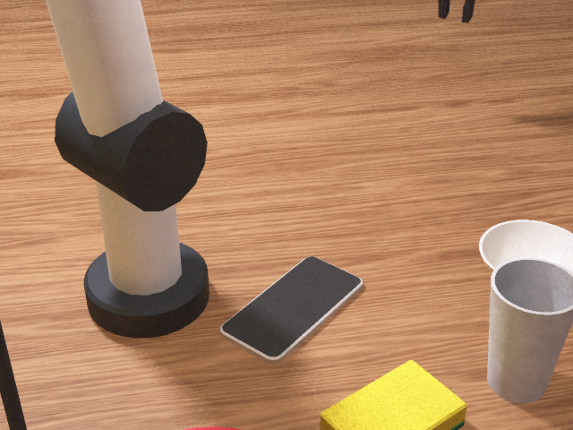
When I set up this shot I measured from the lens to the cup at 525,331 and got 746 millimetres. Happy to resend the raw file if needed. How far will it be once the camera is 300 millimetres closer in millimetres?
446 millimetres

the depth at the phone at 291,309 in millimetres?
Around 896 millimetres

